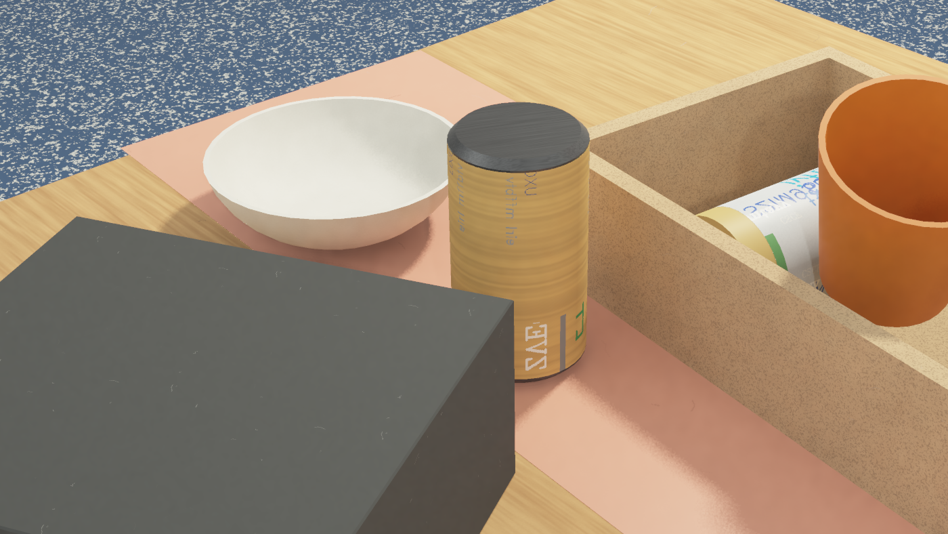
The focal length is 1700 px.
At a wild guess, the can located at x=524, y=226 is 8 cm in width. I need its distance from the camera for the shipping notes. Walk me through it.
Real span ≈ 6.4 cm
Edges: (449, 242), (587, 242)
Span in pixels = 587 − 449 = 138 px
Distance = focal length × real span ÷ span in pixels = 1700 × 6.4 ÷ 138 = 78.8 cm
